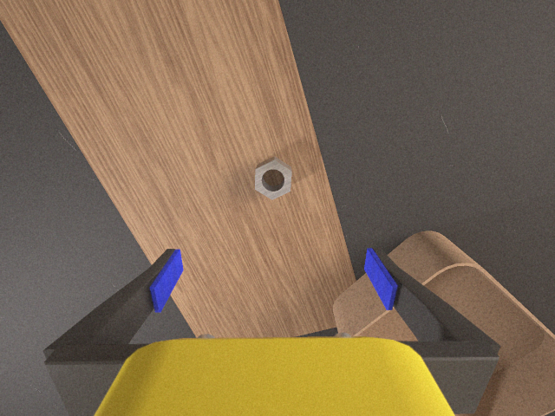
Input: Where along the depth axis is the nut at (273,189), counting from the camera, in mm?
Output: Roughly 239 millimetres.
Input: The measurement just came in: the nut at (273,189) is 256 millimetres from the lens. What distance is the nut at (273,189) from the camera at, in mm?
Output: 256 millimetres.
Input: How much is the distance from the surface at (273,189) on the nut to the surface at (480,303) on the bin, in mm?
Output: Roughly 292 millimetres.
